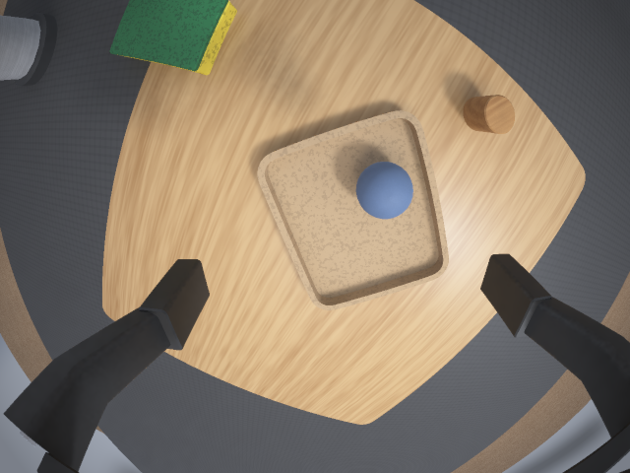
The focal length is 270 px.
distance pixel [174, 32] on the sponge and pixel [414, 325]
33.3 cm

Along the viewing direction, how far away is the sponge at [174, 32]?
13.5 cm

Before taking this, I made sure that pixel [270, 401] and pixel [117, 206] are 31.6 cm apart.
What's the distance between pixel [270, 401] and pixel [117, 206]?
31.6 cm

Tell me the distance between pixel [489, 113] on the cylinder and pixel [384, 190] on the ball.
9.7 cm

